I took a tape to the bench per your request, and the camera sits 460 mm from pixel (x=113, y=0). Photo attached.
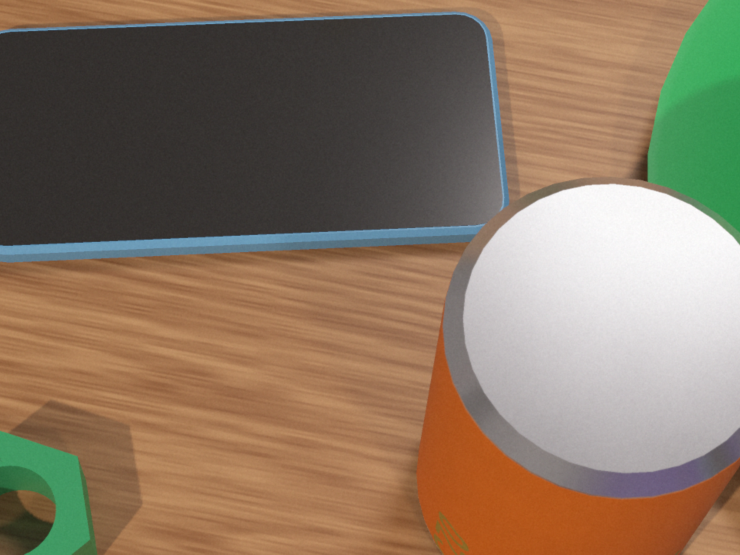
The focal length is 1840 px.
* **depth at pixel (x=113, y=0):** 460 mm
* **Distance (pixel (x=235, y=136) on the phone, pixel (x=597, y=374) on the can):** 144 mm
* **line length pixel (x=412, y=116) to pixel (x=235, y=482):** 99 mm
